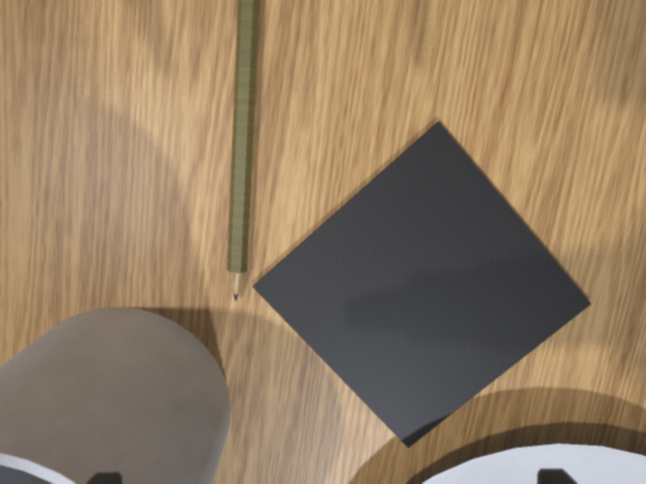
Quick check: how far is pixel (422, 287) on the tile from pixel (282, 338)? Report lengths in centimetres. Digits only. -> 6.1
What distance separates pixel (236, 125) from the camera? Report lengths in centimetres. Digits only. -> 19.9
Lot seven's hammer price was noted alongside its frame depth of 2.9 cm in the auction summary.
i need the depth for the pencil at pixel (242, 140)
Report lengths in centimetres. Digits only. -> 20
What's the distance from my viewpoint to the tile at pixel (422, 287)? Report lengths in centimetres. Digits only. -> 21.7
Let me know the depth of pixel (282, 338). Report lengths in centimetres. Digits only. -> 22.4
